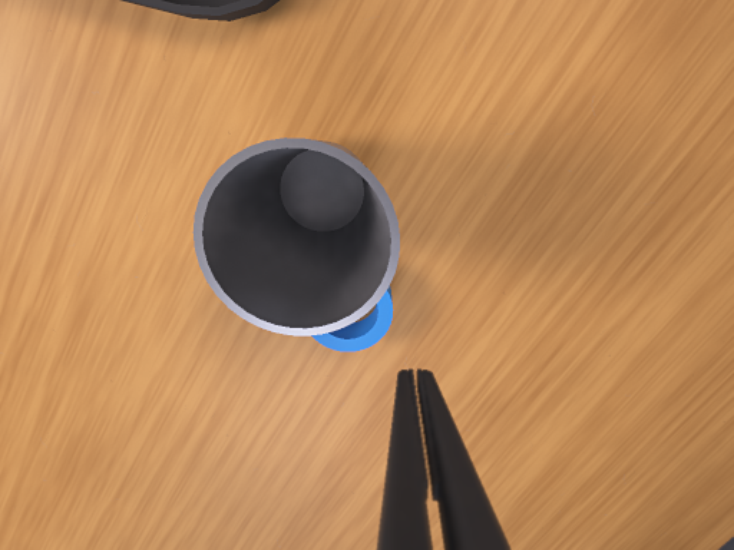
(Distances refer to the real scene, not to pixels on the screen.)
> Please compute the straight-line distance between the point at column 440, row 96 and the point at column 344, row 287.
Around 10.7 cm.
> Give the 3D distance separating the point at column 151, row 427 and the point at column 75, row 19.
Straight line: 22.6 cm.
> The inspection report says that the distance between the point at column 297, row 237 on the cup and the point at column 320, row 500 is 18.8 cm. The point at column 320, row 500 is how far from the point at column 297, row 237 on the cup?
The stated value is 18.8 cm.
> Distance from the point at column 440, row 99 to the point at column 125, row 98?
15.1 cm
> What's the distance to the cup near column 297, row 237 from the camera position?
That's 23.8 cm.
